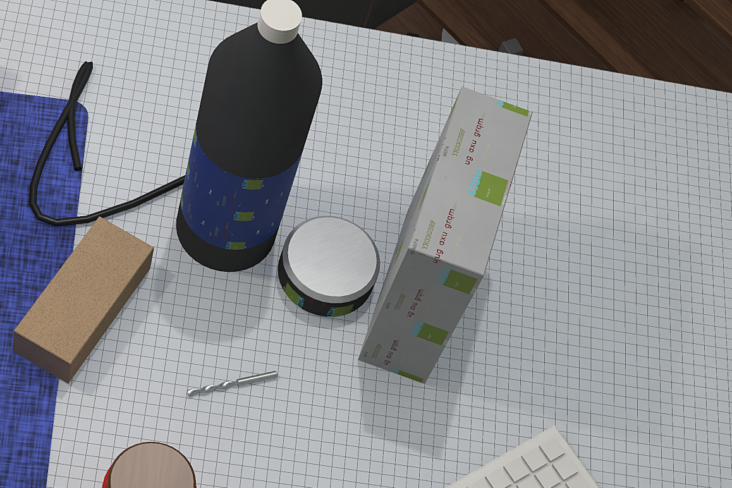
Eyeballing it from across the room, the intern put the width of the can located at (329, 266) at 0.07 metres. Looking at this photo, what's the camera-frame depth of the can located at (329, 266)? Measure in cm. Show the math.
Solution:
True size ~ 8.4 cm
Opposite edges: (281, 250), (375, 282)
Size in pixels = sqrt((375 - 281)**2 + (282 - 250)**2) = 99 px
Focal length ~ 1700 px
Distance from the camera = focal length * true size / size in pixels = 1700 * 8.4 / 99 = 144.2 cm
